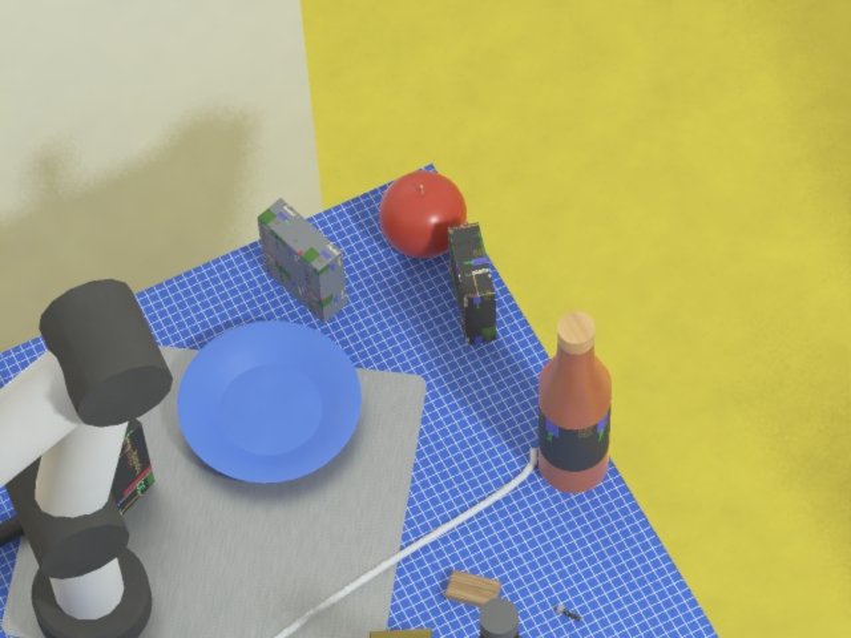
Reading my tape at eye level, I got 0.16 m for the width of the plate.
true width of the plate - 0.16 m
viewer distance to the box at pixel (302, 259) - 2.77 m
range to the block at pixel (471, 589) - 2.69 m
